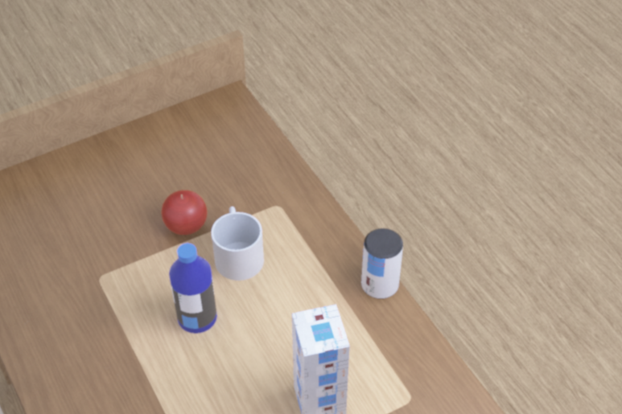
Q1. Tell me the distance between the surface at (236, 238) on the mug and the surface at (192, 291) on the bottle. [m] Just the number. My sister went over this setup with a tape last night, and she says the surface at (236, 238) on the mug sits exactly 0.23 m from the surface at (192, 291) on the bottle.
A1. 0.23

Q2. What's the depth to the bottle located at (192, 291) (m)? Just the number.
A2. 1.6

